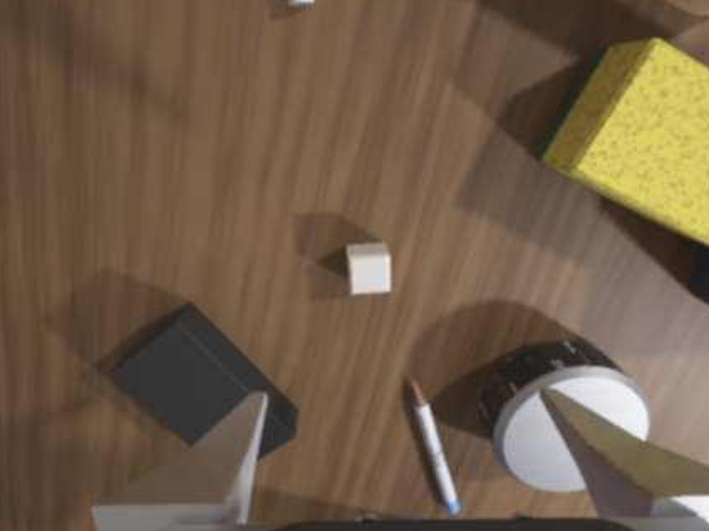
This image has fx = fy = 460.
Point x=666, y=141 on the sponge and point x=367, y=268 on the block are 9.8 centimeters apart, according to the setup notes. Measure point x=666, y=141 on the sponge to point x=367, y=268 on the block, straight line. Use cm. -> 9.8 centimeters
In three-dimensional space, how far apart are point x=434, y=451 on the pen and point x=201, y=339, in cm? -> ~11.3 centimeters
